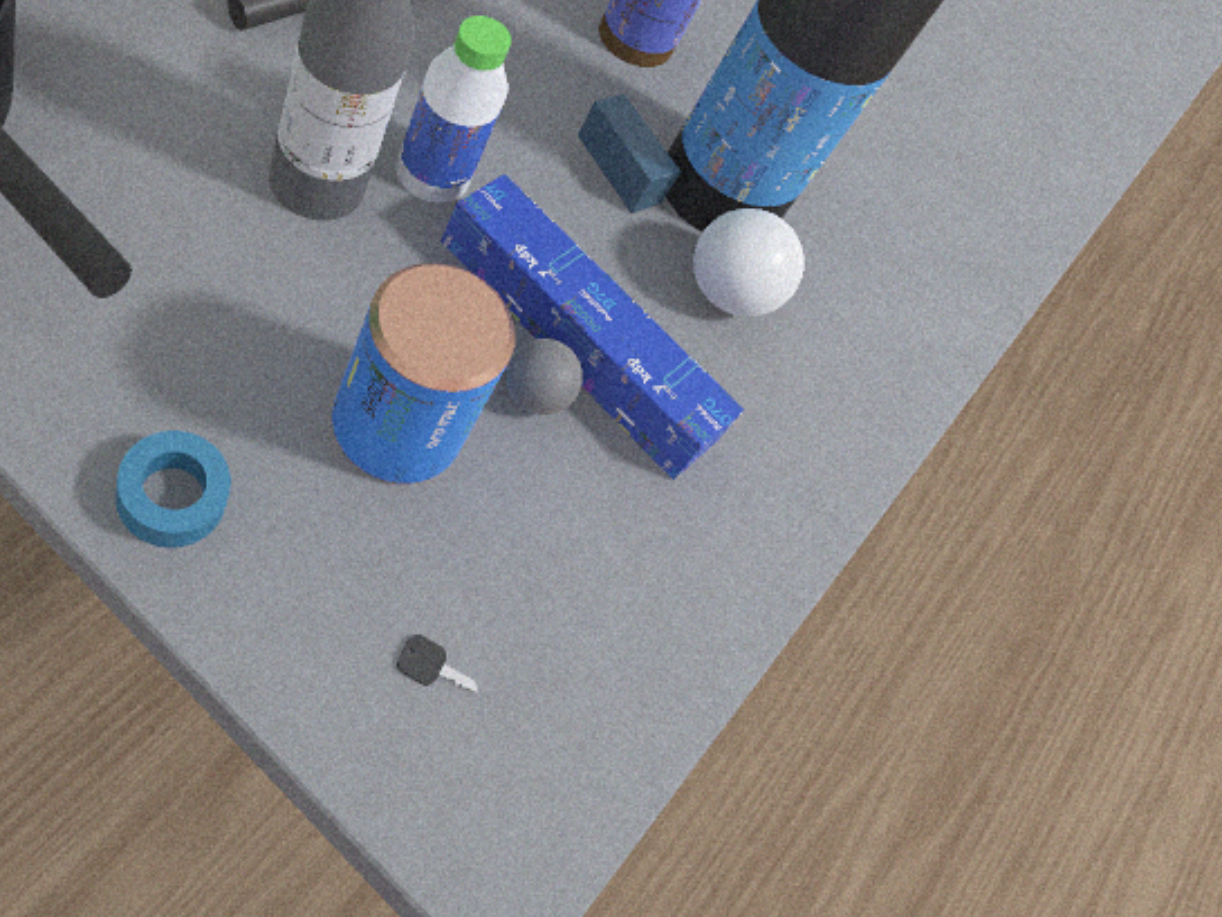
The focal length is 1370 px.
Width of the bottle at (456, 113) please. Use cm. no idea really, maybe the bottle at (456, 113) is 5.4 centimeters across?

About 4.6 centimeters.

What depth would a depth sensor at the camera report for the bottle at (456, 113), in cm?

Maybe 78.6 centimeters.

